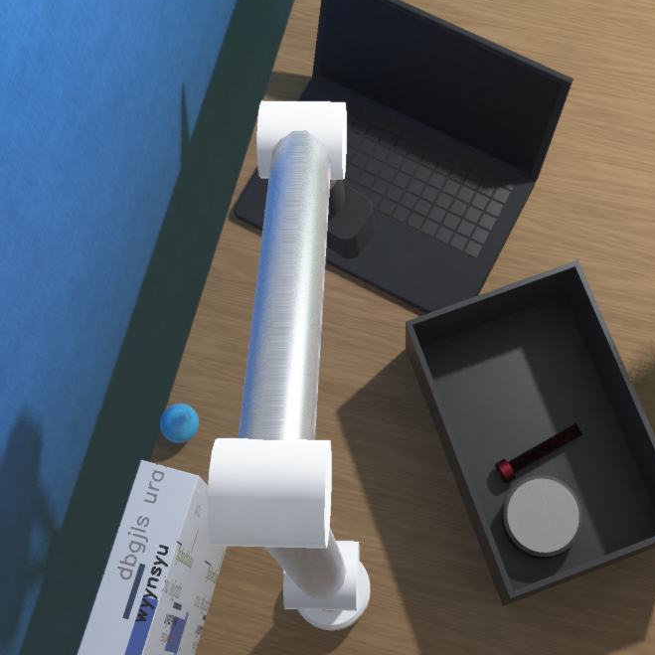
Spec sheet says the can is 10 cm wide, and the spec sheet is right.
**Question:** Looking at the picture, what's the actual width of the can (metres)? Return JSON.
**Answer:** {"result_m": 0.1}

